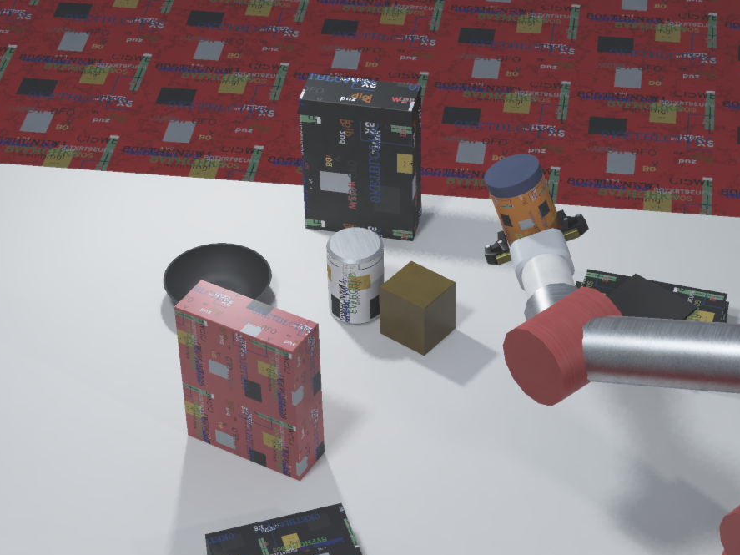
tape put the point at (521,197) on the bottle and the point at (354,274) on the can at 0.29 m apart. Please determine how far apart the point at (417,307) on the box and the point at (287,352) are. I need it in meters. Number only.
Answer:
0.23
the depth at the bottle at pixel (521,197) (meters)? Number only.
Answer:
1.81
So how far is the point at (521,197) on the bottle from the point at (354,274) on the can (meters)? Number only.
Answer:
0.29
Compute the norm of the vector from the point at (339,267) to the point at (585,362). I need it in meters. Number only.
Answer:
0.45
